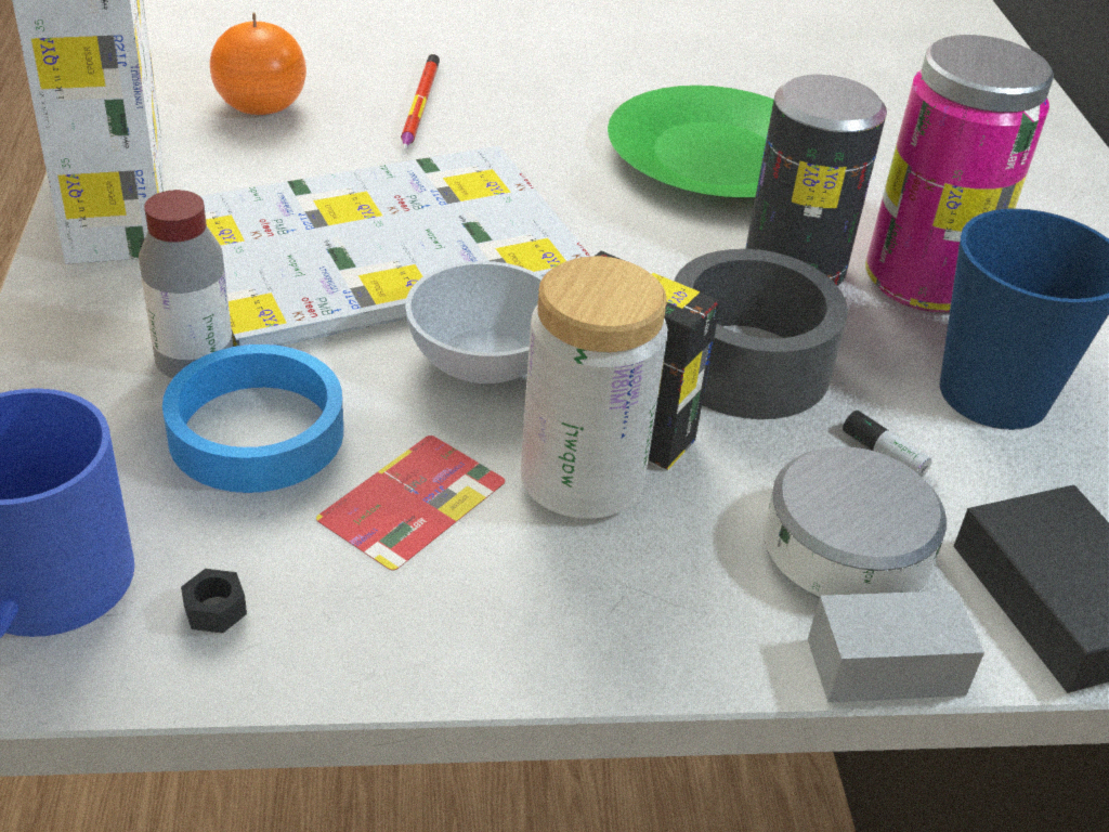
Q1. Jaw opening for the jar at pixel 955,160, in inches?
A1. 3 inches

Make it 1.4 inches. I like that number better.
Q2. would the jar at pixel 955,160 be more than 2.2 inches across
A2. yes

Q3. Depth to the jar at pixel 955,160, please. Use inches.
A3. 30.4 inches

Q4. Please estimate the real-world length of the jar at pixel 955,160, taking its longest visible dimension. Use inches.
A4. 6.5 inches

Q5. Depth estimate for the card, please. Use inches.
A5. 26.9 inches

